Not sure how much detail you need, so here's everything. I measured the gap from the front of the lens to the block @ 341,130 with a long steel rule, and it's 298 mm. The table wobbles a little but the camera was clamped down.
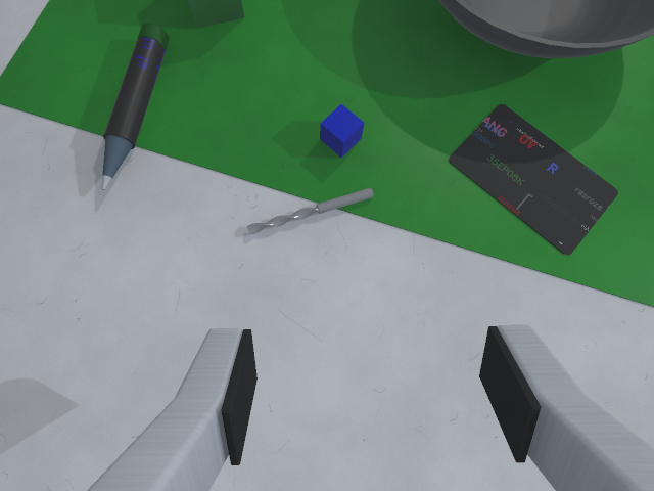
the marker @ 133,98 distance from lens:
303 mm
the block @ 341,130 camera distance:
298 mm
